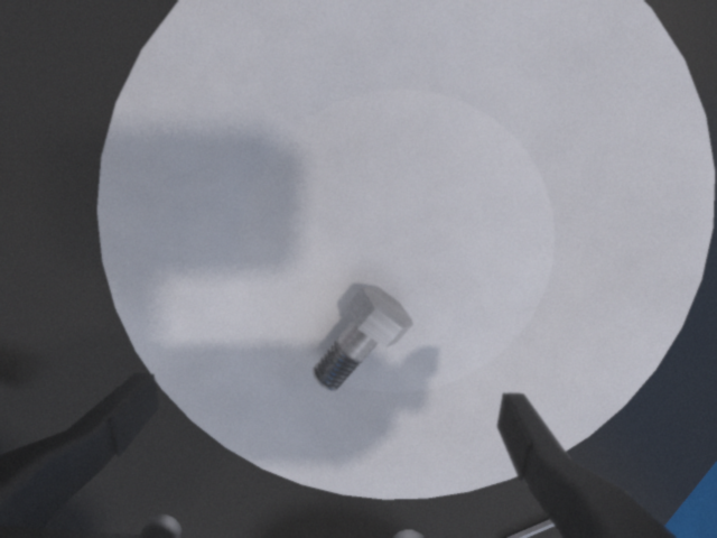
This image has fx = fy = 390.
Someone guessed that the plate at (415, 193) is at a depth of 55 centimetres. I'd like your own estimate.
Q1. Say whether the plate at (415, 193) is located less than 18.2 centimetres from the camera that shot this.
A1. Yes.

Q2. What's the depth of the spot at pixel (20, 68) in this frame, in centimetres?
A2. About 12.2 centimetres.

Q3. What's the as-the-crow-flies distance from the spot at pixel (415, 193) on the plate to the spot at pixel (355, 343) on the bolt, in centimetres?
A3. Just about 5.2 centimetres.

